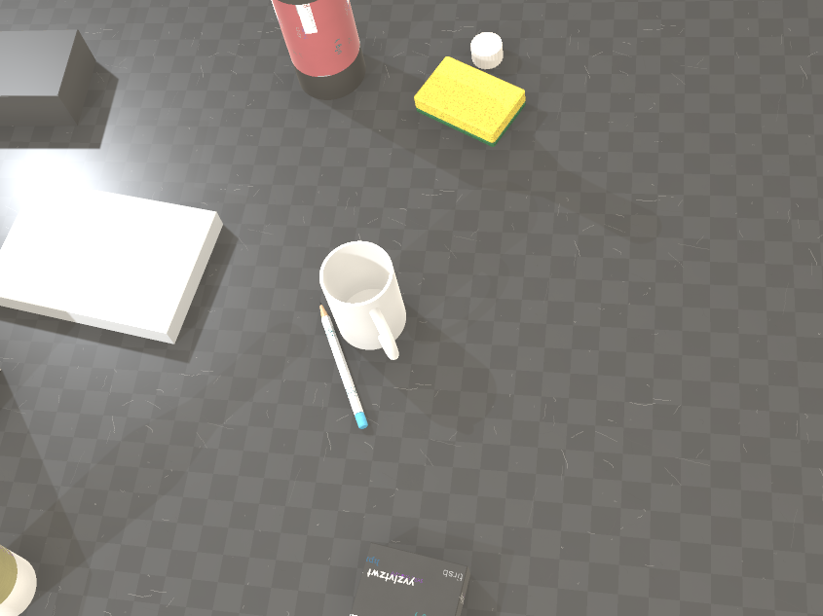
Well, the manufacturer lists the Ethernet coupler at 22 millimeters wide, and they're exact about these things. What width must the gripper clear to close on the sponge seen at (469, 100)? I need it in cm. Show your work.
Distance from the camera ≈ 114.3 cm
Opposite edges: (456, 129), (483, 72)
Span in pixels = √((483 − 456)² + (129 − 72)²) = 63 px
Focal length ≈ 1100 px
True span = distance from the camera × span in pixels / focal length = 114.3 × 63 / 1100 = 6.5 cm
